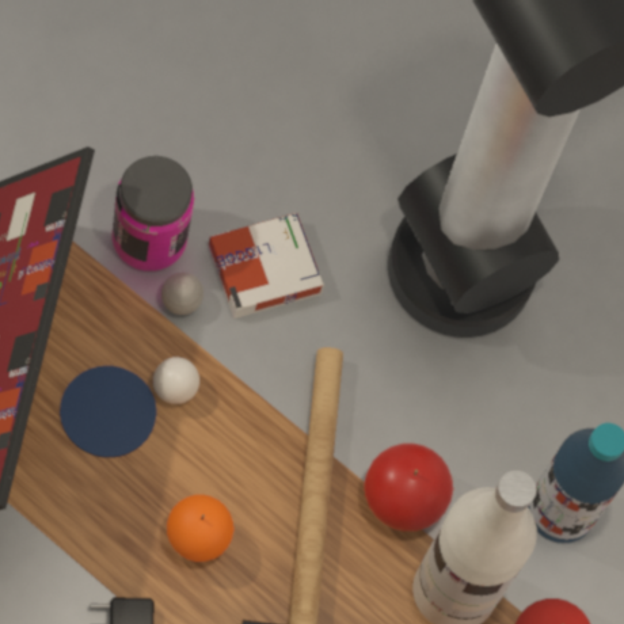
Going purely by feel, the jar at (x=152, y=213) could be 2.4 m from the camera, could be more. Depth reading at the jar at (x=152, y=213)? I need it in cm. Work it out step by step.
True size ≈ 7.1 cm
Edges: (114, 209), (191, 217)
Size in pixels = √((191 − 114)² + (217 − 209)²) = 77 px
Focal length ≈ 2570 px
Depth = focal length × true size / size in pixels = 2570 × 7.1 / 77 = 237.0 cm
